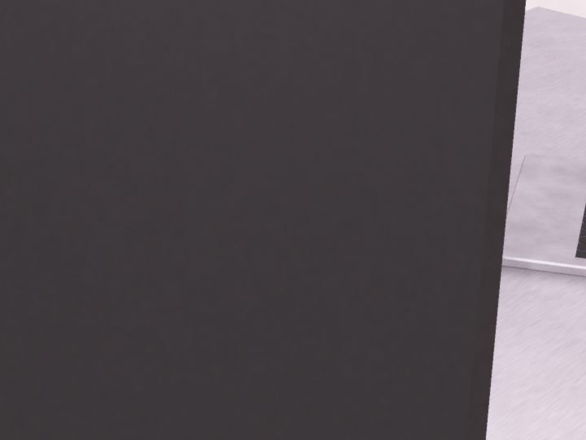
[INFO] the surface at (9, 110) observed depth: 1.01 m
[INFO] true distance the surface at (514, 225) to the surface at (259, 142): 0.897 m
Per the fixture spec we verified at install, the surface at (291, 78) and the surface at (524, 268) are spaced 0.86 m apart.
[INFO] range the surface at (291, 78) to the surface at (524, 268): 0.86 m
